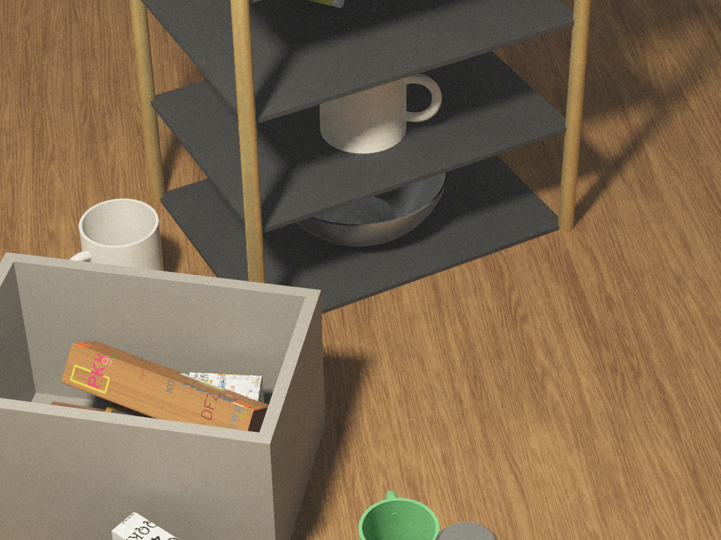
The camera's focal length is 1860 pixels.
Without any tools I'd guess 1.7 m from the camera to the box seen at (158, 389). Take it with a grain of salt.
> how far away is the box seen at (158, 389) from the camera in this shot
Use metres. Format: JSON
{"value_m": 1.68}
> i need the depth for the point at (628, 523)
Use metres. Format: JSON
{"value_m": 1.69}
